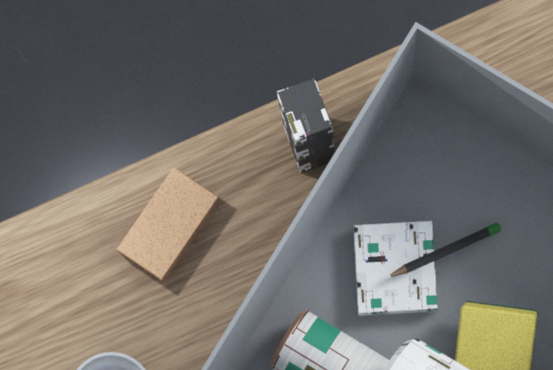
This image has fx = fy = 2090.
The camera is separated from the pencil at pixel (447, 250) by 203 centimetres.
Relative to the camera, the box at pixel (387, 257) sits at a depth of 204 centimetres.
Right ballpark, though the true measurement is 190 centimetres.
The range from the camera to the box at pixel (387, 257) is 190 centimetres.
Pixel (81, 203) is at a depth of 195 centimetres.
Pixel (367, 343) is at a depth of 192 centimetres.
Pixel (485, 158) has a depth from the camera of 194 centimetres.
